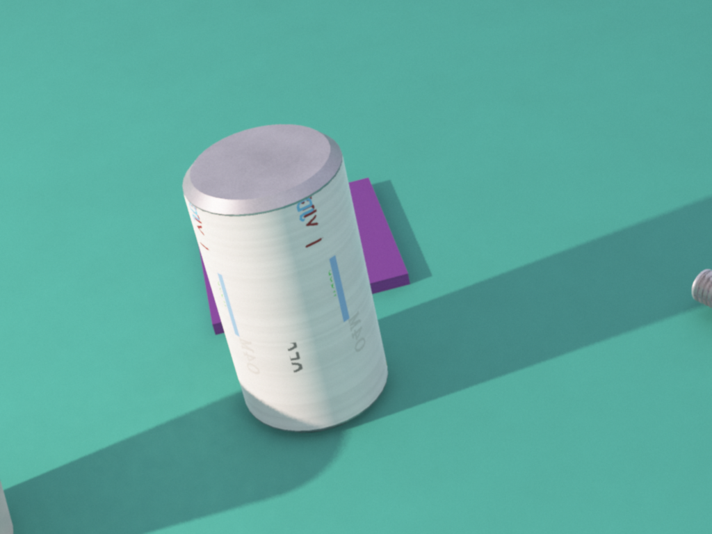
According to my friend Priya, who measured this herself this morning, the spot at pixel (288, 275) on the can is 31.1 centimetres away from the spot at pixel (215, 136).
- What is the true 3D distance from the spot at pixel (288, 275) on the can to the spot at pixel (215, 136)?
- 31.1 centimetres.
